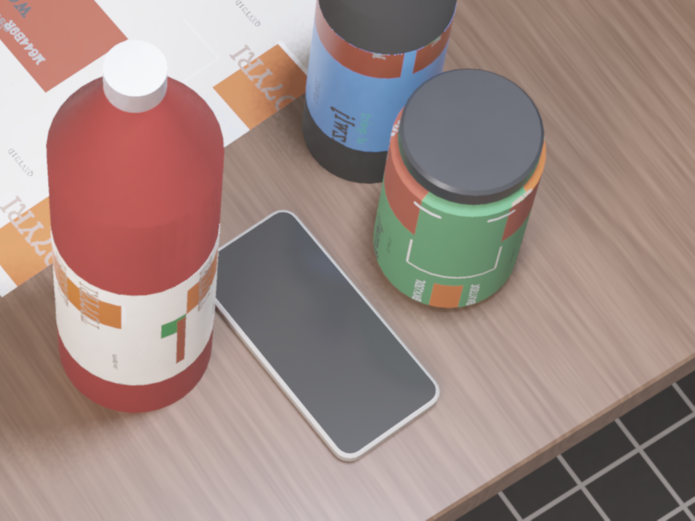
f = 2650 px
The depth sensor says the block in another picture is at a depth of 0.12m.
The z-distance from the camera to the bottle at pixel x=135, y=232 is 1.29m.
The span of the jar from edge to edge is 0.08m.
